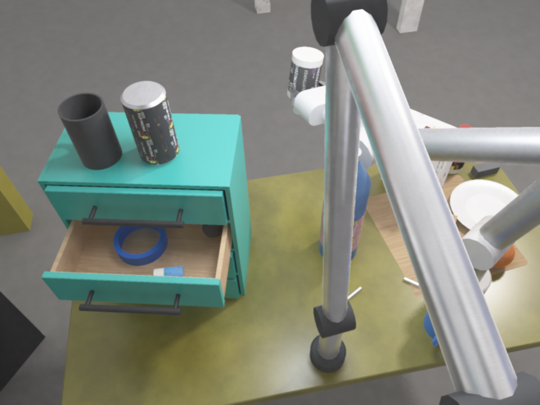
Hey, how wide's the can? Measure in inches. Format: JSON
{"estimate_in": 2.5}
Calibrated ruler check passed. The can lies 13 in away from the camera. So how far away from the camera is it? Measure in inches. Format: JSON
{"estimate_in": 13}
